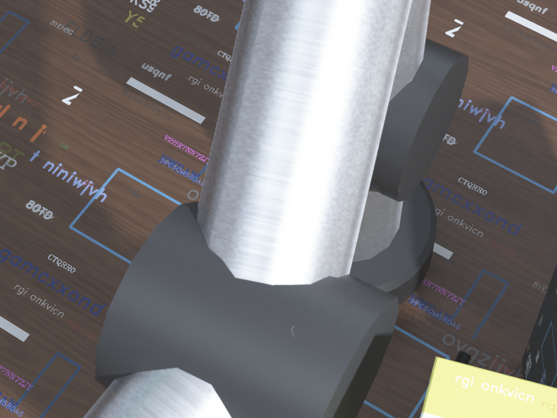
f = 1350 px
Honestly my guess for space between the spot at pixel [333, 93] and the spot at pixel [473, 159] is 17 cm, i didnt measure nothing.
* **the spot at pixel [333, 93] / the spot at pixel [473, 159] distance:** 39 cm
